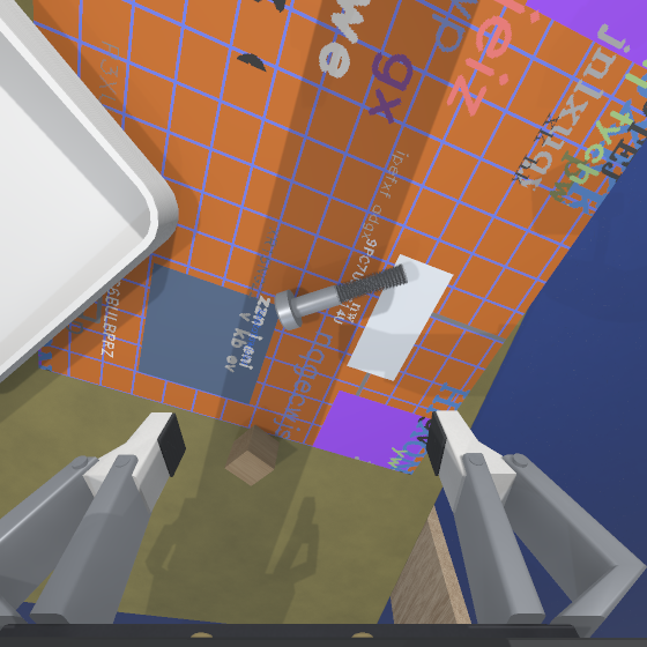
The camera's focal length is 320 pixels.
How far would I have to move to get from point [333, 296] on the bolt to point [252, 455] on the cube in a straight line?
A straight line from point [333, 296] on the bolt to point [252, 455] on the cube would be 167 millimetres long.
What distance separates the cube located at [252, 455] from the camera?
The cube located at [252, 455] is at a depth of 292 millimetres.
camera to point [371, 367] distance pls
The range from the camera to point [371, 367] is 288 millimetres.
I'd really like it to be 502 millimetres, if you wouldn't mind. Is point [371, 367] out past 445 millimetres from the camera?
no
